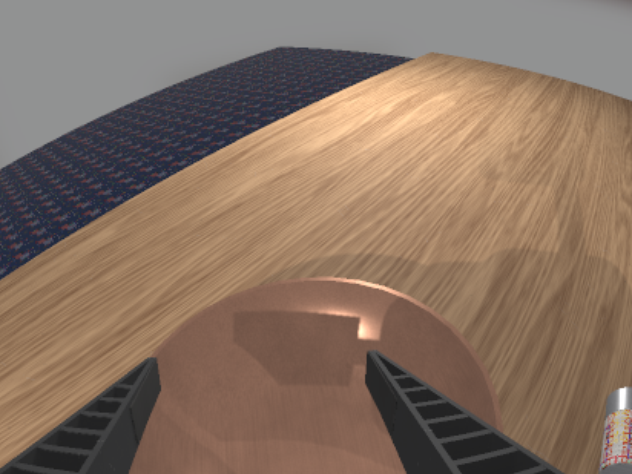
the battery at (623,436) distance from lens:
159 mm
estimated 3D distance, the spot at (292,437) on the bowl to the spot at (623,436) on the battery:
189 mm
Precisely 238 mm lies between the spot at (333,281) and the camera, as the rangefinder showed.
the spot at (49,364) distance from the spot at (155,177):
2534 mm
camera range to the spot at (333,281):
238 mm
